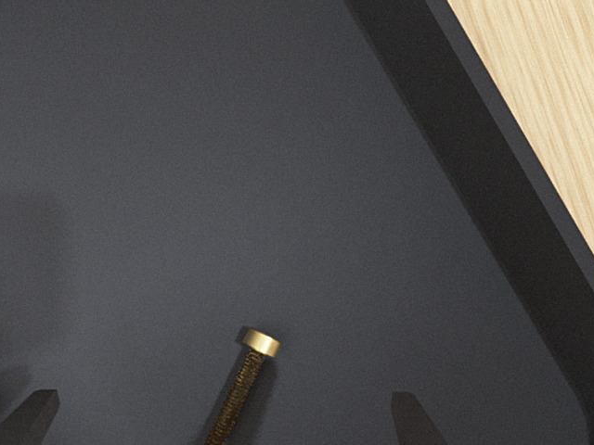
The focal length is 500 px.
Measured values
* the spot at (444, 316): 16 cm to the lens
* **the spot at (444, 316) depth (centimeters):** 16
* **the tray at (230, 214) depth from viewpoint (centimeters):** 14
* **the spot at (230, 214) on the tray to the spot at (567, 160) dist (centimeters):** 13
